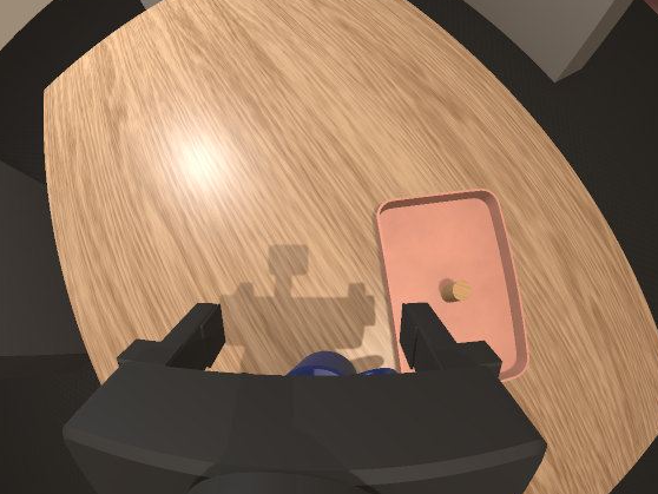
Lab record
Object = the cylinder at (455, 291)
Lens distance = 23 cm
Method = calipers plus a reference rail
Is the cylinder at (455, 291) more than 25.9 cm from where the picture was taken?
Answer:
no
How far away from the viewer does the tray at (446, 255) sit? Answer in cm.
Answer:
26.9 cm
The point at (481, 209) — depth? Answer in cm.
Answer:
27.6 cm
